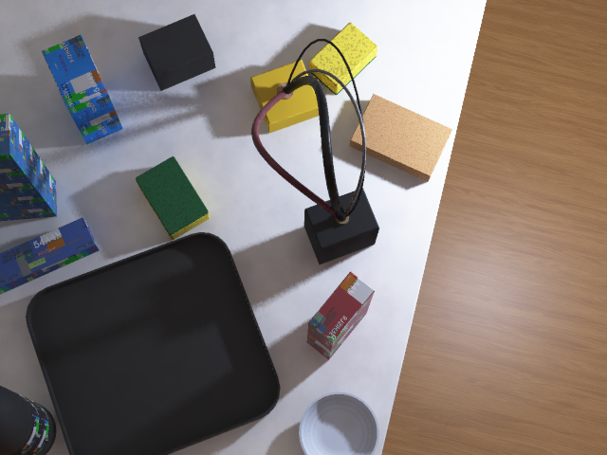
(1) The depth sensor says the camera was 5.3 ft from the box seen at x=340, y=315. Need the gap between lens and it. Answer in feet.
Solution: 5.3 ft
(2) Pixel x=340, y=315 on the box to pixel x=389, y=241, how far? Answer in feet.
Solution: 0.8 ft
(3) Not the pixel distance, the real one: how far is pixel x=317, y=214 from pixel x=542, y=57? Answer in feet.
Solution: 3.7 ft
